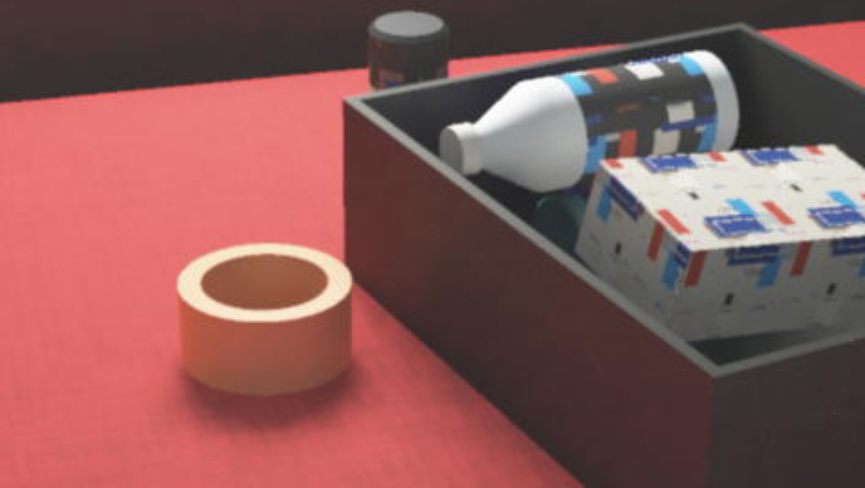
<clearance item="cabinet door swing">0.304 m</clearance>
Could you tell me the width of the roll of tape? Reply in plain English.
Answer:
Width-wise, the roll of tape comes in at 0.099 m.
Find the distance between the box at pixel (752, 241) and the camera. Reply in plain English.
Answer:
The z-distance from the camera to the box at pixel (752, 241) is 1.144 m.
